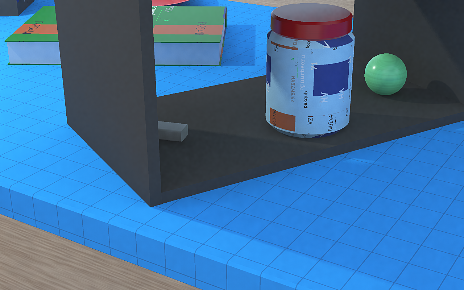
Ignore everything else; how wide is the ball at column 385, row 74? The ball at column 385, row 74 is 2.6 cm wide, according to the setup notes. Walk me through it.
Actual size ≈ 2.6 cm (your figure)
No estimate is needed, so the answer is 2.6 cm.
